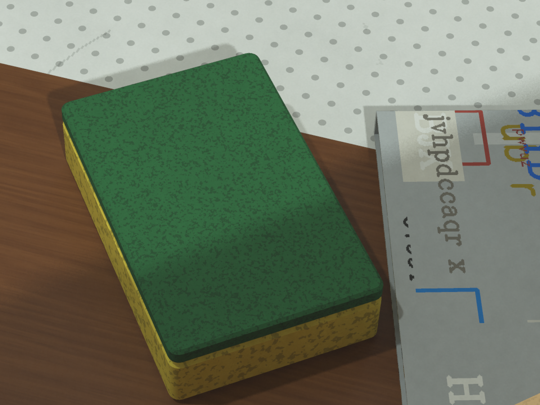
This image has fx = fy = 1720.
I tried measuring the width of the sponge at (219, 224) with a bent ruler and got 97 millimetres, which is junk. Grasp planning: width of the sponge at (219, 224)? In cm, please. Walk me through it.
Distance from the camera ~ 53.3 cm
Edges: (113, 266), (323, 174)
Apparent span = sqrt((323 - 113)**2 + (266 - 174)**2) = 229 px
Actual span = distance from the camera * apparent span / focal length = 53.3 * 229 / 1720 = 7.1 cm
